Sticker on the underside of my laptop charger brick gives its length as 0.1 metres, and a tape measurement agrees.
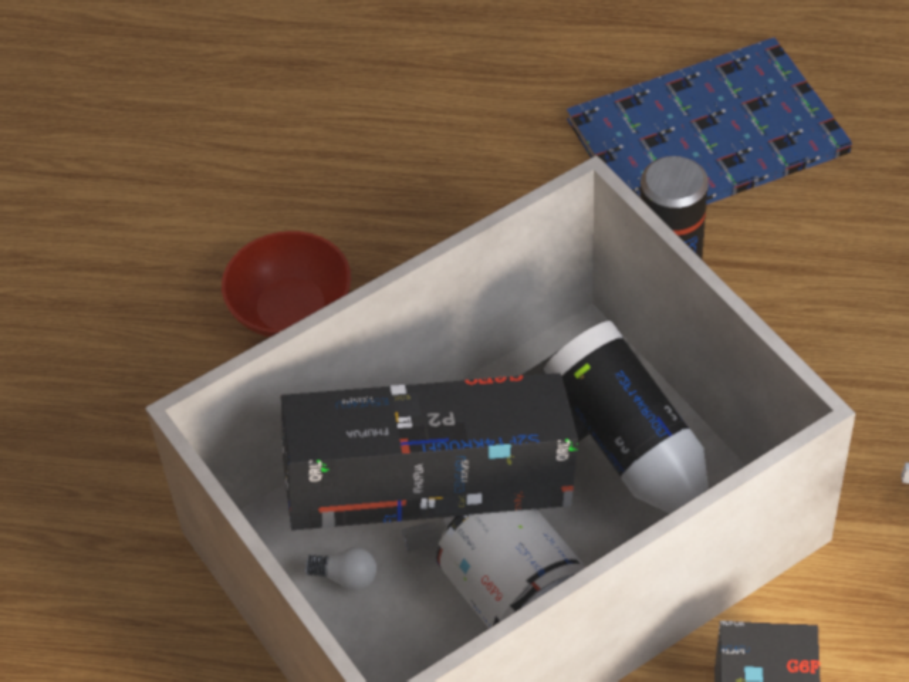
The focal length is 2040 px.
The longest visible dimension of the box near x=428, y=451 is 0.21 metres.
